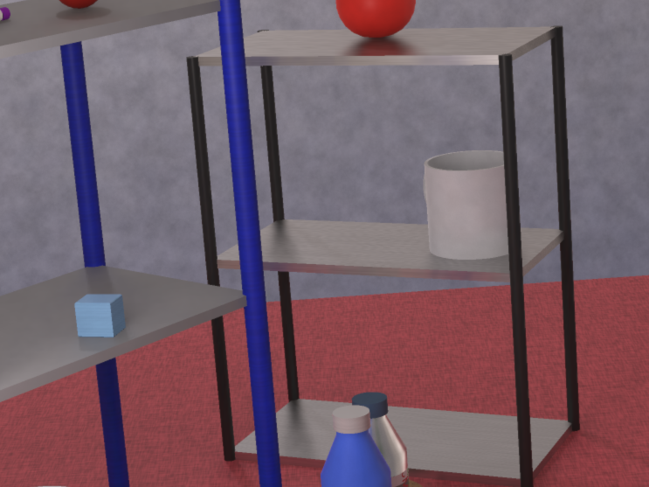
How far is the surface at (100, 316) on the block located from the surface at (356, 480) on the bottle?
Around 0.24 m

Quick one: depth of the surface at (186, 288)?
Around 1.54 m

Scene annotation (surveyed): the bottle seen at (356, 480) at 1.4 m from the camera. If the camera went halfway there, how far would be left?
0.7 m

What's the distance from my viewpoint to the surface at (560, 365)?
Around 1.99 m

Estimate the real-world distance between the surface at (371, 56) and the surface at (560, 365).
Around 0.53 m

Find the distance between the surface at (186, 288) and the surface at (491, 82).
Around 2.93 m

